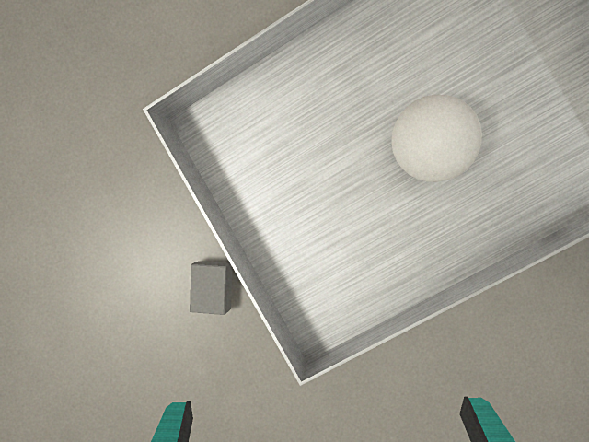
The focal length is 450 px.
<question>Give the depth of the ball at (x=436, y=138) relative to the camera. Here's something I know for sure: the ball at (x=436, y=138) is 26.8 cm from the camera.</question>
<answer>From what you told me, 26.8 cm.</answer>
